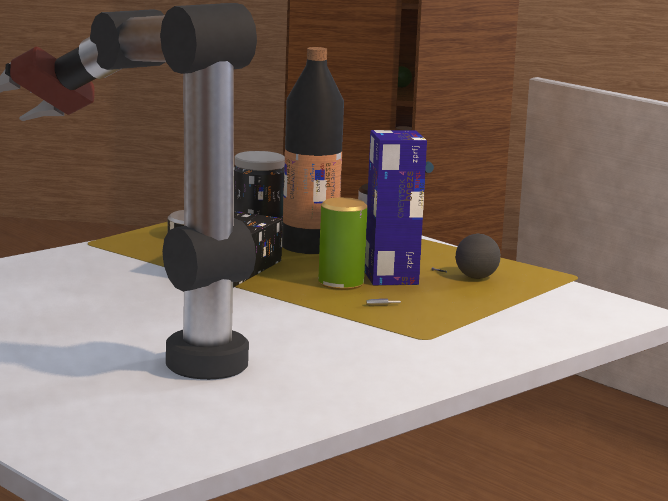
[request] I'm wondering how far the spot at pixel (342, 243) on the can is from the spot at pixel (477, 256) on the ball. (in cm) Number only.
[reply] 21
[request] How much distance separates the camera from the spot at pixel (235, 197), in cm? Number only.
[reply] 250
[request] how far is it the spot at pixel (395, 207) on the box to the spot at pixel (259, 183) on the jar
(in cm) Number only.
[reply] 29
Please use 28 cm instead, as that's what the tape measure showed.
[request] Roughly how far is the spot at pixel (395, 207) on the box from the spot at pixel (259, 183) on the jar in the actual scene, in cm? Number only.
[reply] 28
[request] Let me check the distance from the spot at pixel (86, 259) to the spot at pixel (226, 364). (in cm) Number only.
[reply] 52
